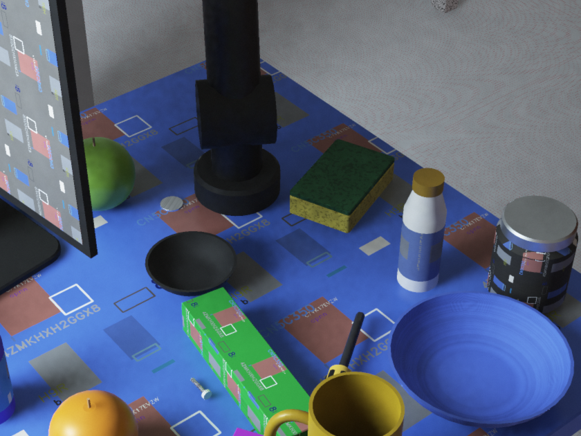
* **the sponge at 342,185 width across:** 8 cm
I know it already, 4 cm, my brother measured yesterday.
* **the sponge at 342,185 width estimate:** 4 cm
